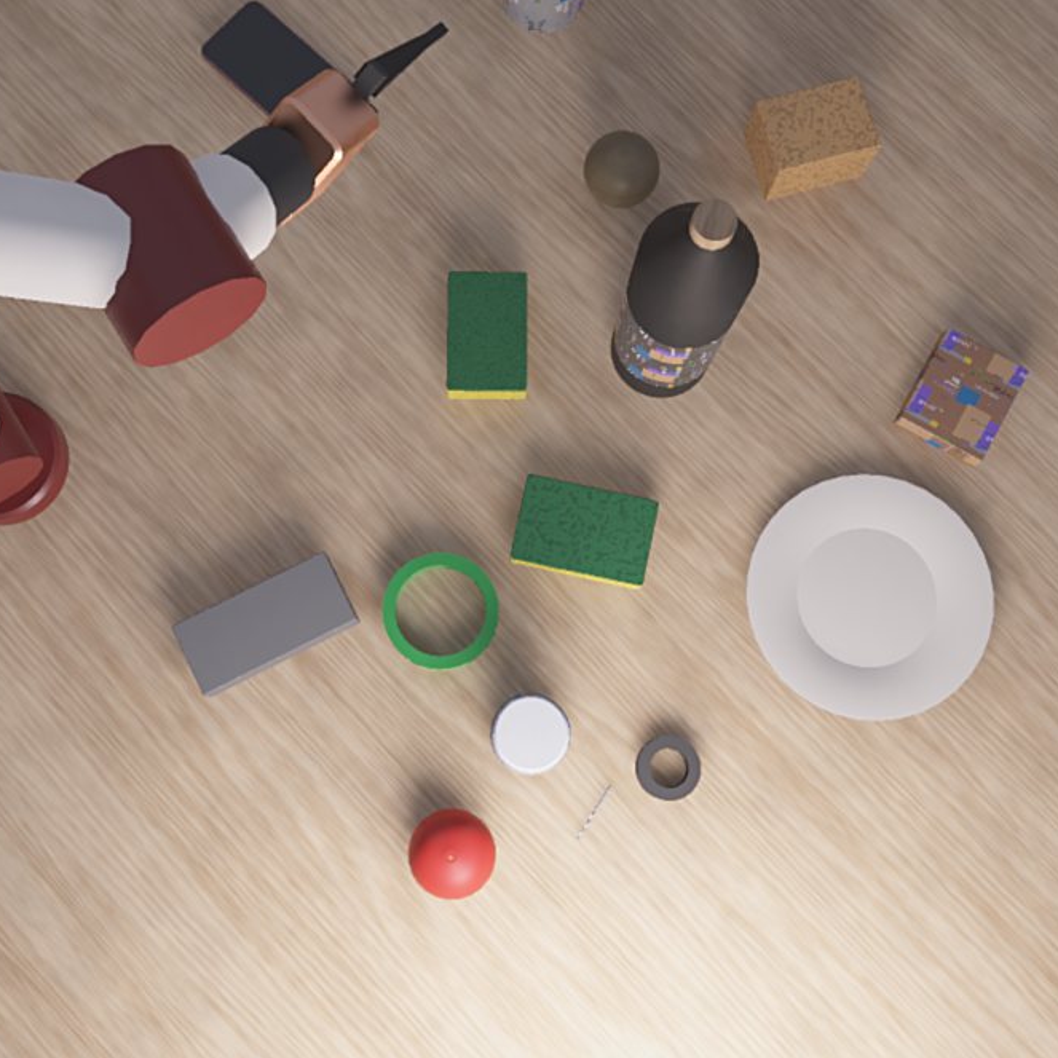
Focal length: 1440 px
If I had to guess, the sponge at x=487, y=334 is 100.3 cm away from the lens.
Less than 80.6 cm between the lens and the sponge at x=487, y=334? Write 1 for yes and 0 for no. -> 0
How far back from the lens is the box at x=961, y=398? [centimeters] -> 122.9
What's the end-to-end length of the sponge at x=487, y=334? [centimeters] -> 11.1
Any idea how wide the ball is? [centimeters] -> 6.4
